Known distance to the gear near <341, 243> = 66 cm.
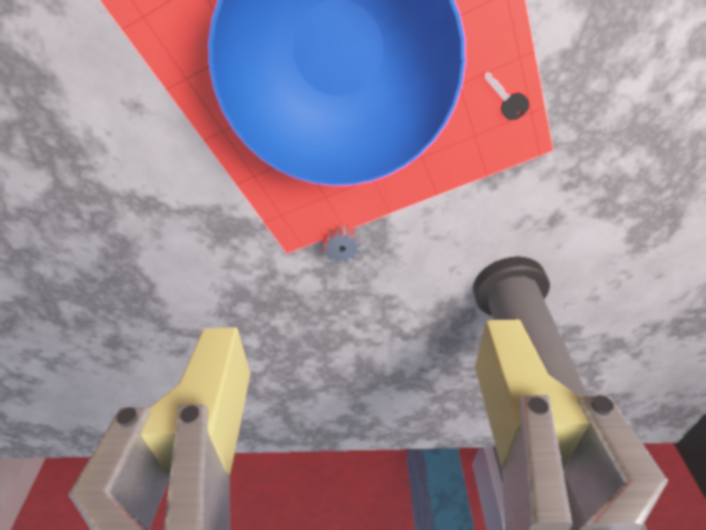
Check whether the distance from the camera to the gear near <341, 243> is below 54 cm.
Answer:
no
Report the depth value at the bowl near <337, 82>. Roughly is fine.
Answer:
The camera is 52 cm from the bowl near <337, 82>.
